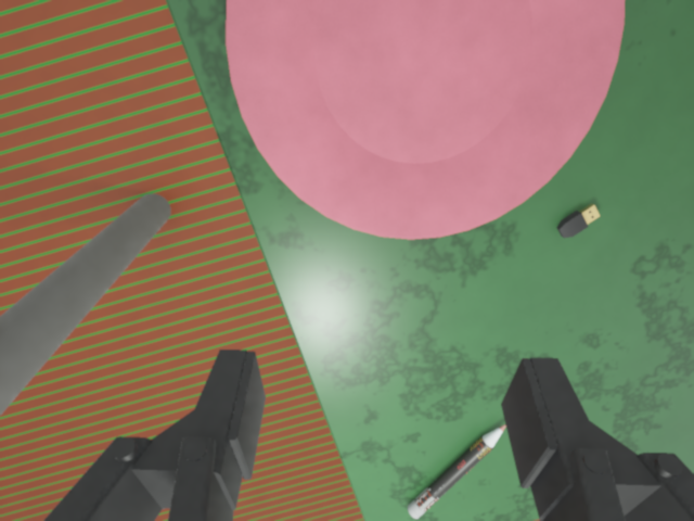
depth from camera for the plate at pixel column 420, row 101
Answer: About 31.9 centimetres.
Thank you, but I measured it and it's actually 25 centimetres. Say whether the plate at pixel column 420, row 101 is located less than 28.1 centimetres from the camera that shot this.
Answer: Yes.
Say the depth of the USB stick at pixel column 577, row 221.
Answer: About 28.5 centimetres.
